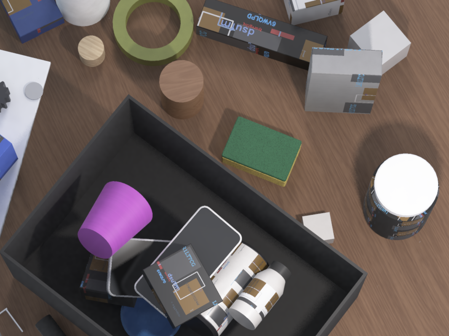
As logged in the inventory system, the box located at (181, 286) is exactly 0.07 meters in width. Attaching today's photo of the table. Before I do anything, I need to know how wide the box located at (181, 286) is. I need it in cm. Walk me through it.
True size = 7.0 cm (given)
No estimate is needed, so the answer is 7.0 cm.
